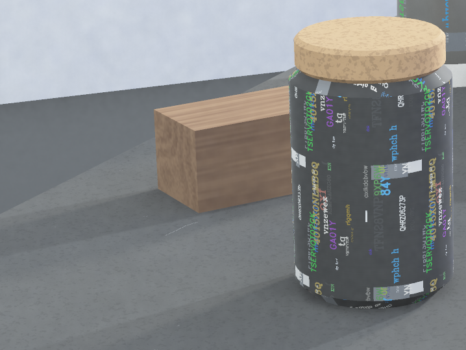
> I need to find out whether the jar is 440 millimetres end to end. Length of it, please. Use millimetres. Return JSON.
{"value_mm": 135}
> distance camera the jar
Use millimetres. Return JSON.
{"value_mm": 887}
